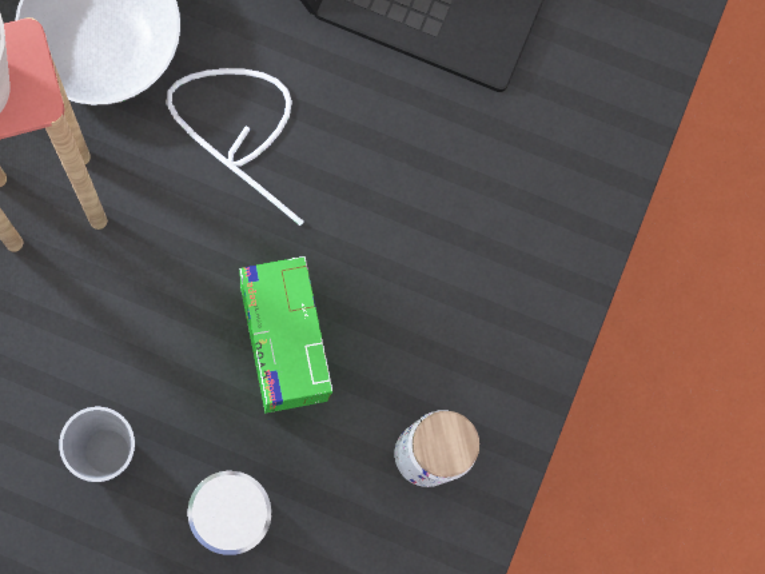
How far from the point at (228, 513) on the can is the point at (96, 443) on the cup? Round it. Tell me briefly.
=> That's roughly 18 cm.
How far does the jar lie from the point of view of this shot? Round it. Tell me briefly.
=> Depth: 109 cm.
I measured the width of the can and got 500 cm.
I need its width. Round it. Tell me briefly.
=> It looks closer to 7 cm, so I'd double-check that 500 cm.
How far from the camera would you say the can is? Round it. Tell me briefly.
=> It's roughly 110 cm from the lens.
